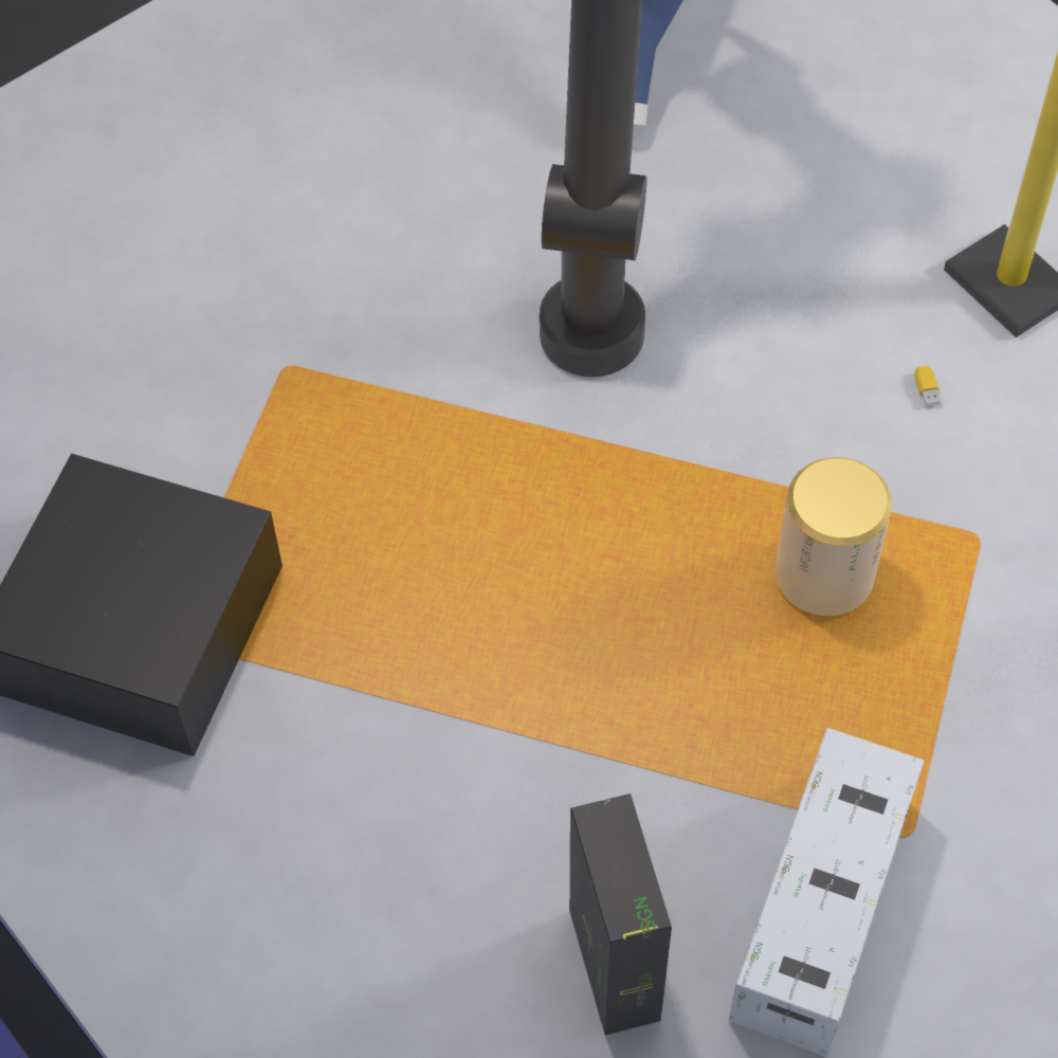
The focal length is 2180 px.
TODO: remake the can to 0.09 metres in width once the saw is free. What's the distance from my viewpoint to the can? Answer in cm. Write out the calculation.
Actual size ~ 7.1 cm
Edges: (781, 526), (881, 546)
Apparent size = sqrt((881 - 781)**2 + (546 - 526)**2) = 102 px
Depth = focal length * actual size / apparent size = 2180 * 7.1 / 102 = 151.7 cm
